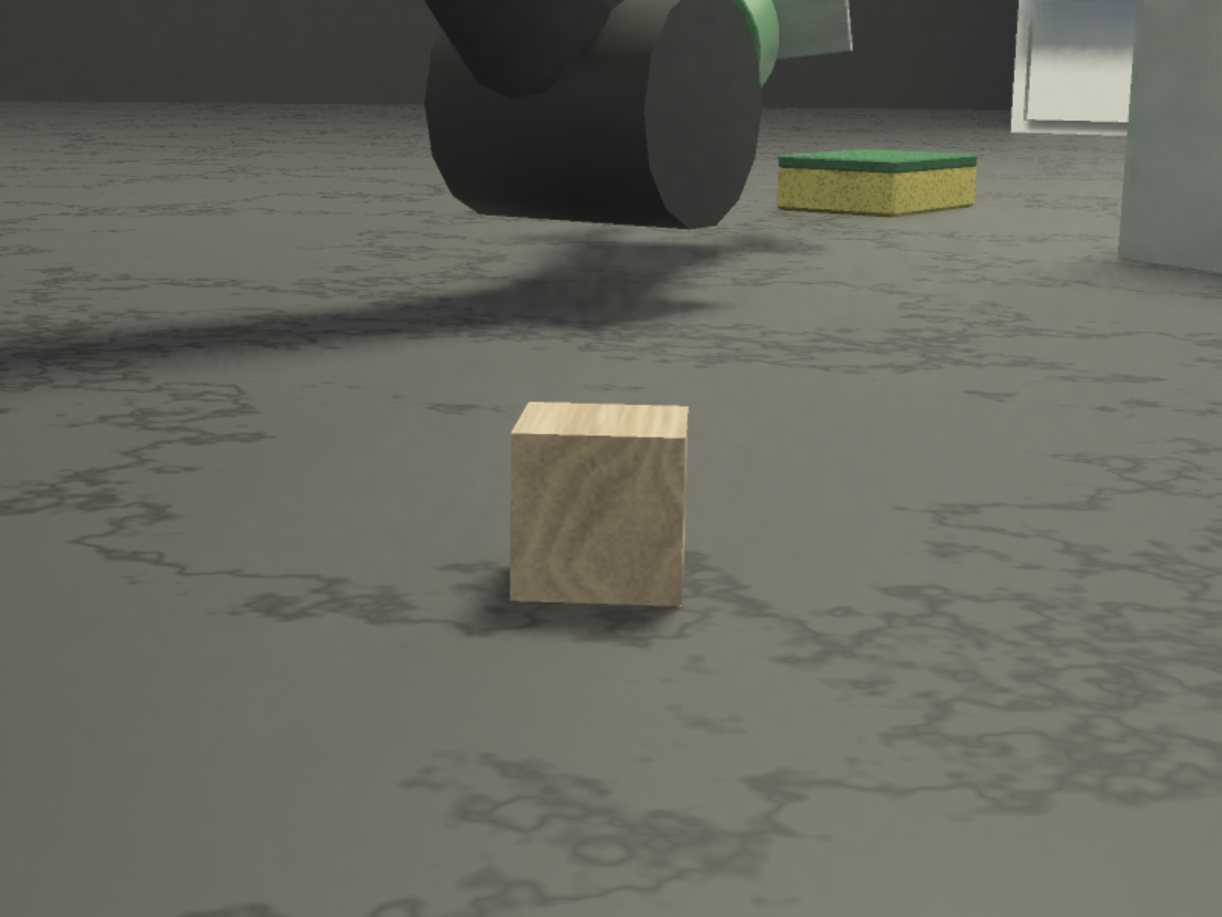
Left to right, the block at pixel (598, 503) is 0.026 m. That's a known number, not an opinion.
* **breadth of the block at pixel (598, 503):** 0.026 m
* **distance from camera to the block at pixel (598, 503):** 0.274 m
